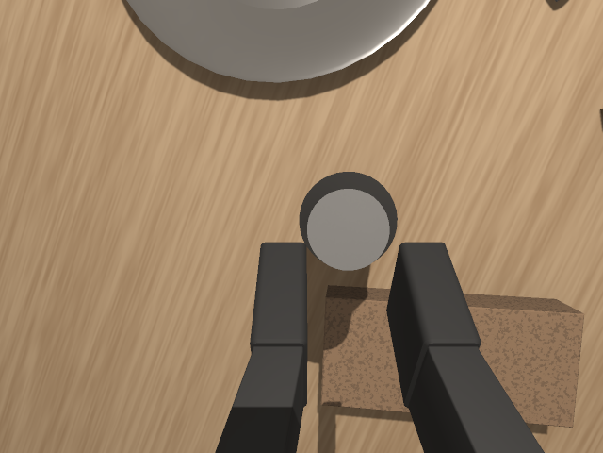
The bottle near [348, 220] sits 15.4 cm from the camera.
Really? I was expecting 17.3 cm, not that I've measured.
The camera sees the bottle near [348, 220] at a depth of 15.4 cm.
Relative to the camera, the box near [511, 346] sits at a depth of 26 cm.
